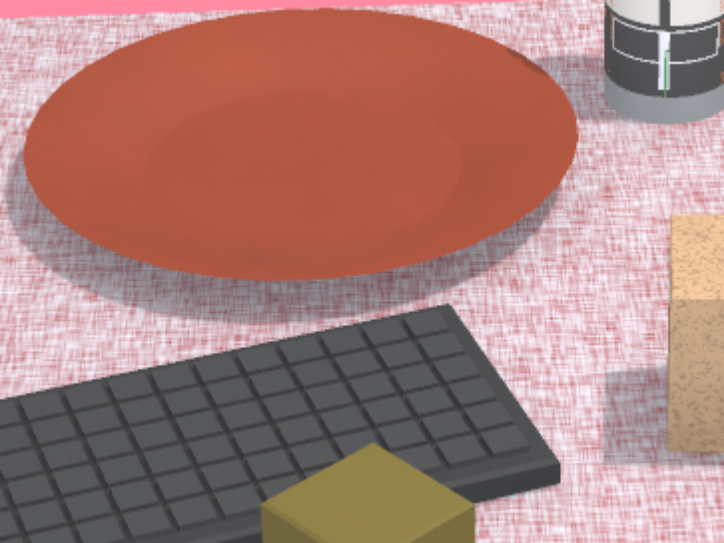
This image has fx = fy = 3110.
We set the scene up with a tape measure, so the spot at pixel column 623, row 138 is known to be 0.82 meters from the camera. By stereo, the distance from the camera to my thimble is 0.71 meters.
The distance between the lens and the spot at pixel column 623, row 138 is 0.82 meters.
